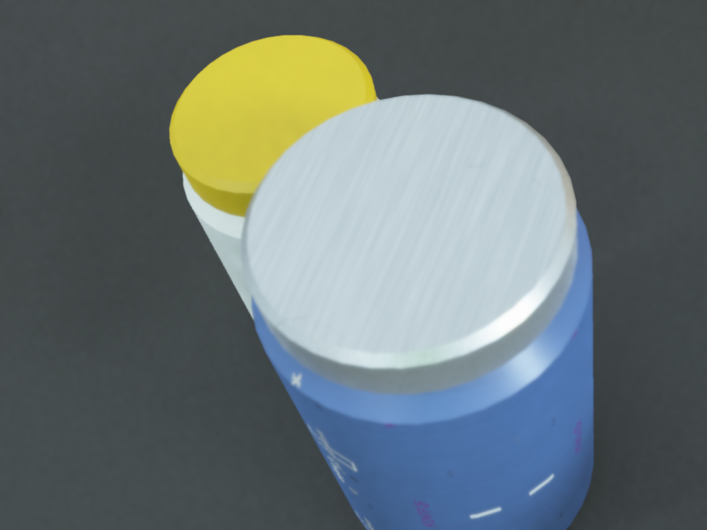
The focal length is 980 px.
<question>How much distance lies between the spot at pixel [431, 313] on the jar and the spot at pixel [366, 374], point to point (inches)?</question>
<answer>0.7 inches.</answer>
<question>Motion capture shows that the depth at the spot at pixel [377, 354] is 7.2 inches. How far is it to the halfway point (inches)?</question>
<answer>3.6 inches.</answer>
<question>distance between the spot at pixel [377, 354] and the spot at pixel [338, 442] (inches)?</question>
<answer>1.7 inches.</answer>
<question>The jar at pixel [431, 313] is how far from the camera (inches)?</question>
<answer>7.3 inches.</answer>
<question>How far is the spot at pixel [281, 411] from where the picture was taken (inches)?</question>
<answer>12.7 inches.</answer>
